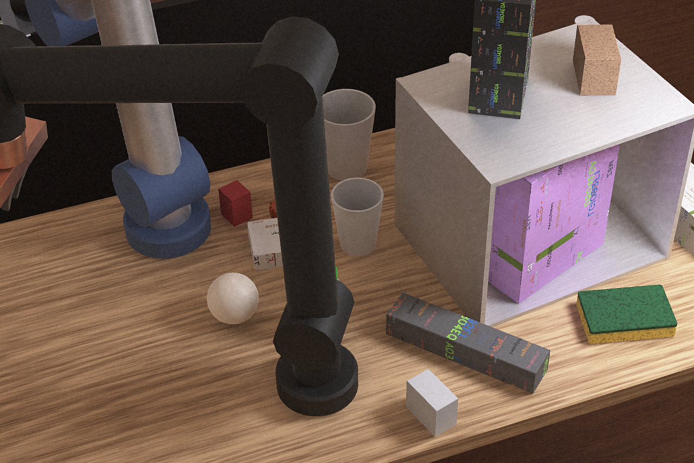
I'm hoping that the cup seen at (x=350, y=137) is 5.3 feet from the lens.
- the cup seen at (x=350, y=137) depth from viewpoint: 5.8 feet
